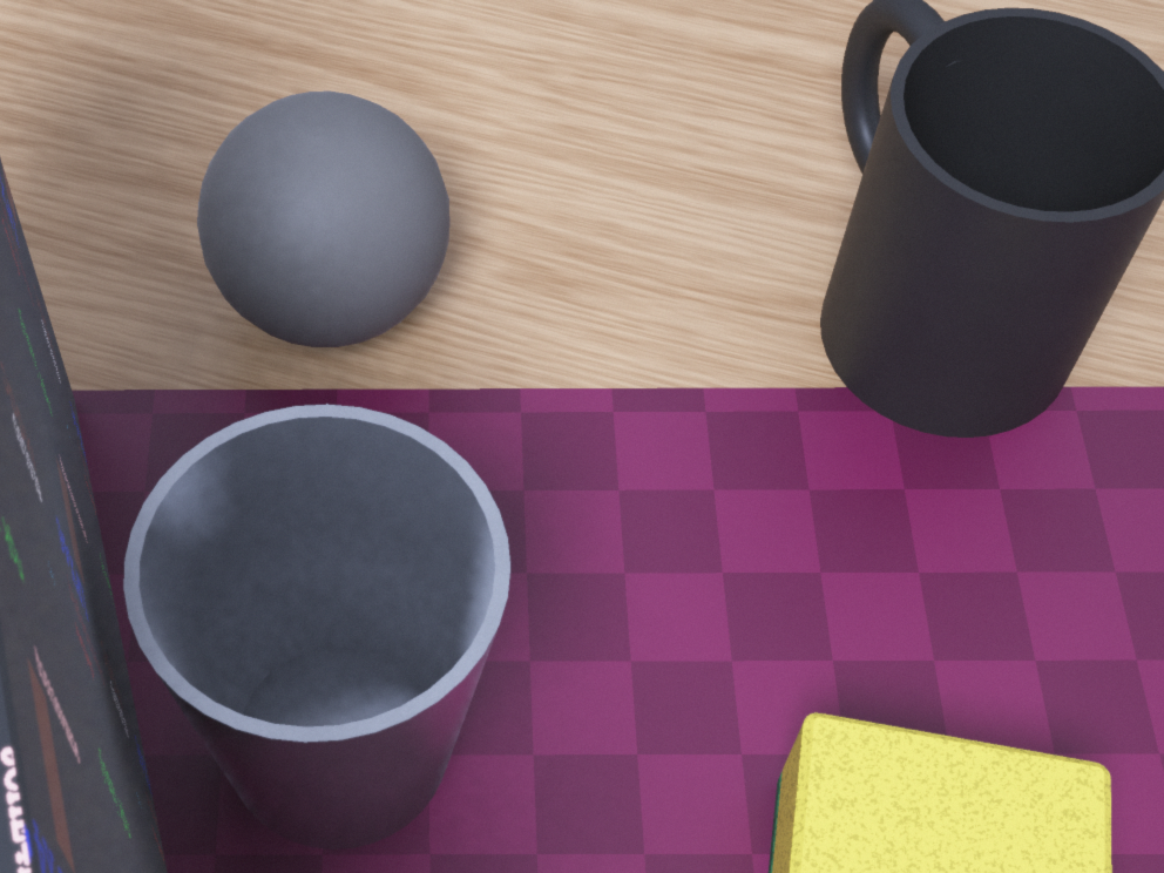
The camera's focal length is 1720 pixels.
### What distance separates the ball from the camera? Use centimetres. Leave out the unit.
42.3

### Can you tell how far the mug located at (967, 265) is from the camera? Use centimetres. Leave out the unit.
40.2

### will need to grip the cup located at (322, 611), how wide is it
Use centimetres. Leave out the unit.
7.4

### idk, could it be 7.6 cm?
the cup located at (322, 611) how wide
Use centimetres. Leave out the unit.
7.4

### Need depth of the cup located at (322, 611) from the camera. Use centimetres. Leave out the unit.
40.9

